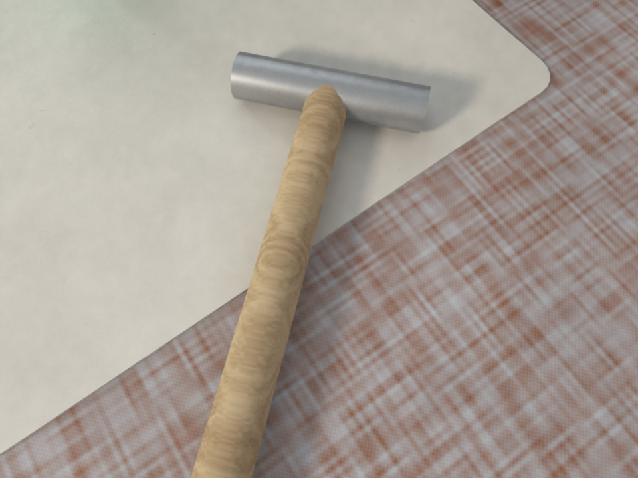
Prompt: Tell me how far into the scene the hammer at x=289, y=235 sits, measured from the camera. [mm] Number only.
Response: 233

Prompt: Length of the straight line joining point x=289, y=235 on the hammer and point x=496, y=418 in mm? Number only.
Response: 130

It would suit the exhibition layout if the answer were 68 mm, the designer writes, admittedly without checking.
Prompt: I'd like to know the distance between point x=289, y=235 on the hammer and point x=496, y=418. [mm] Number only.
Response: 130

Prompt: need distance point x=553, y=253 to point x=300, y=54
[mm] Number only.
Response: 192

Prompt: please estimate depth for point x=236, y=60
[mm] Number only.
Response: 272

